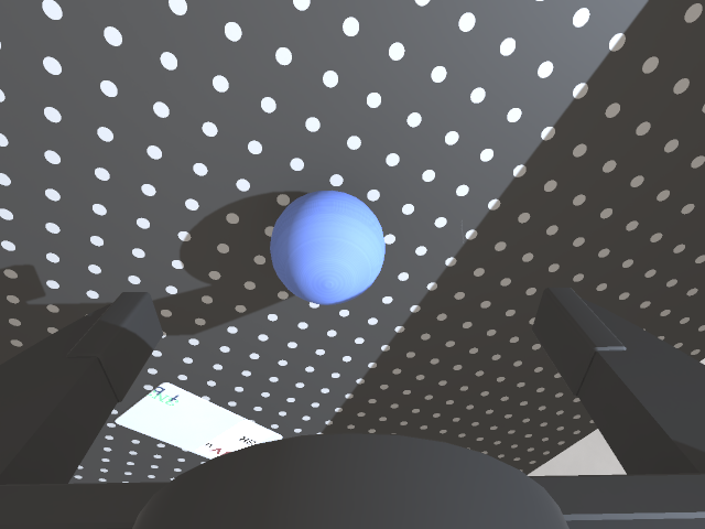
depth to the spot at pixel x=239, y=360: 0.197 m.
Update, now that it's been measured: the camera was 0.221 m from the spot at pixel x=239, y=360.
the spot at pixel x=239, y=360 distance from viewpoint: 0.221 m.
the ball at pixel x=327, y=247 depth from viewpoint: 0.126 m.
